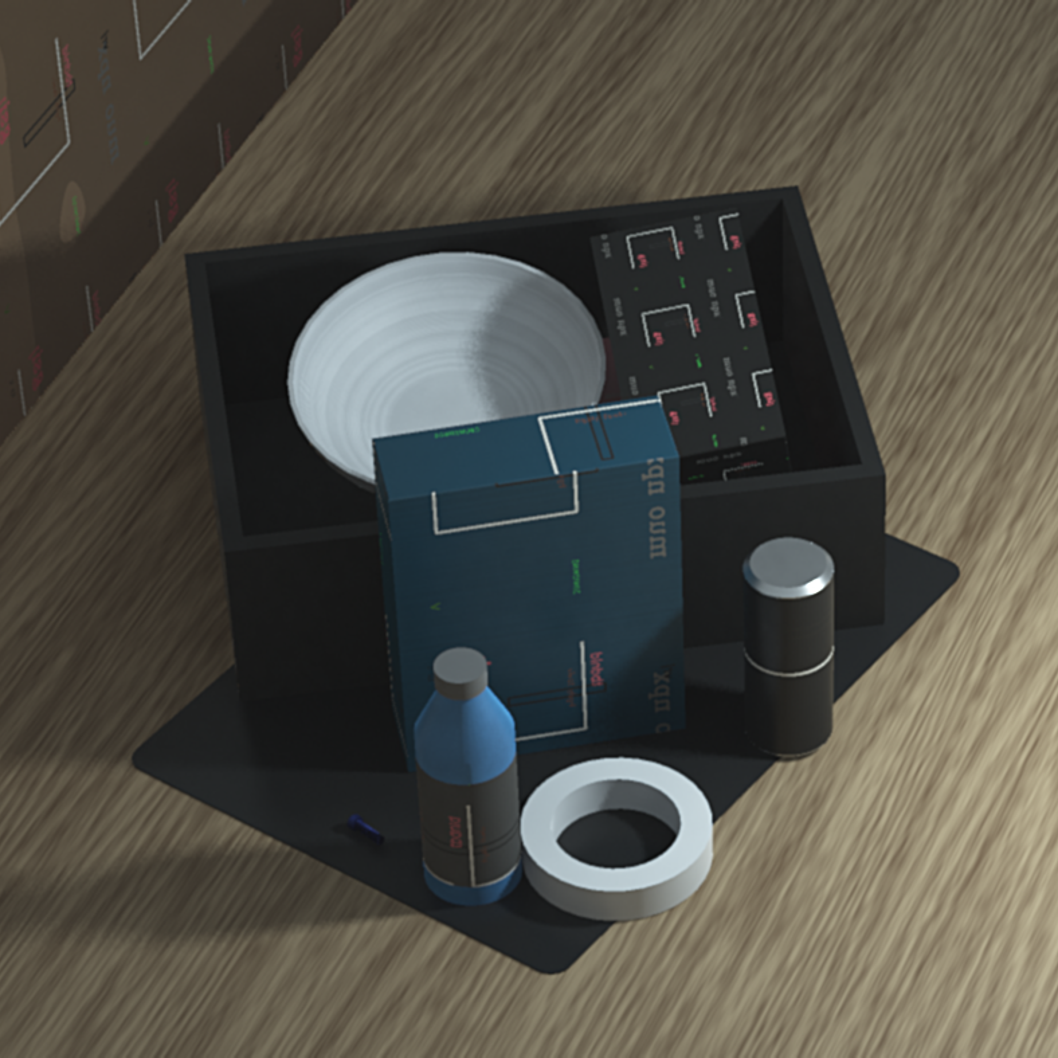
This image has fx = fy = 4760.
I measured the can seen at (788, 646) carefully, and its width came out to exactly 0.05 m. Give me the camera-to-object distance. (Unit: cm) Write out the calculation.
True size ≈ 5.0 cm, as given
Edge pixels: (744, 647), (833, 647)
Size in pixels = 833 − 744 = 89 px
Depth = focal length × true size / size in pixels = 4760 × 5.0 / 89 = 267.4 cm
